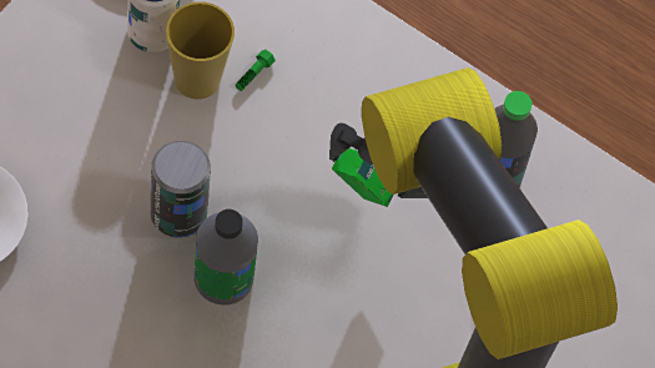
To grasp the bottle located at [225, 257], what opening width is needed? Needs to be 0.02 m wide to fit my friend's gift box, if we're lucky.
0.06 m.
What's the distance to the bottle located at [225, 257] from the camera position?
2.74 m.
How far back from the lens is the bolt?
2.97 m.
